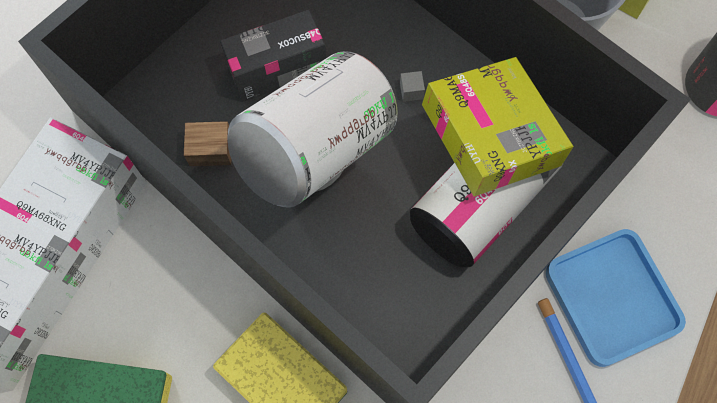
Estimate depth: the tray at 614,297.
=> 669 mm
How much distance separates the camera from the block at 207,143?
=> 690 mm
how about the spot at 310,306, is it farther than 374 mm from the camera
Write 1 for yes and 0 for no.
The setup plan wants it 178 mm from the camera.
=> 1
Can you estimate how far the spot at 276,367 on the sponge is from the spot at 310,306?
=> 103 mm
